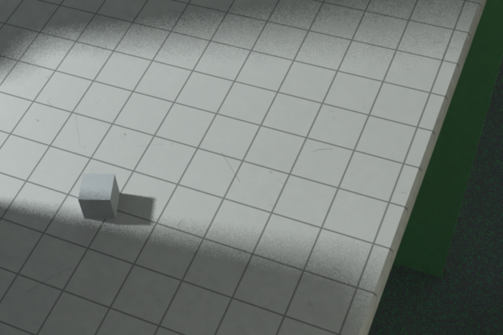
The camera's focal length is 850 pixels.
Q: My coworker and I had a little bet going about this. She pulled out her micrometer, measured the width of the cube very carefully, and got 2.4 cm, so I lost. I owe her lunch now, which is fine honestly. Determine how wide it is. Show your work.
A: Physical span ~ 2.4 cm (given)
Answer: 2.4 cm
